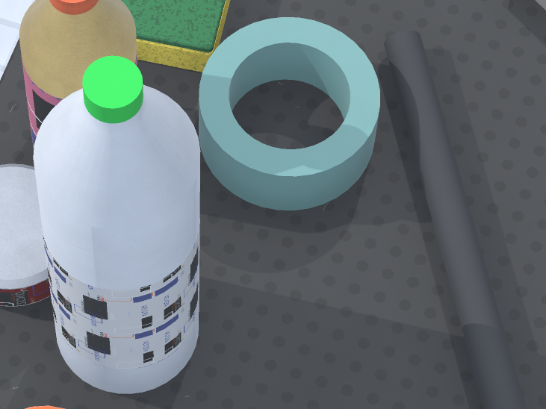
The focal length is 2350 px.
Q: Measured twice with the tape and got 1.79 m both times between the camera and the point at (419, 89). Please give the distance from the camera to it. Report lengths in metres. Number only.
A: 1.79
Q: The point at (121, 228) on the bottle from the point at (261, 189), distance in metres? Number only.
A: 0.31
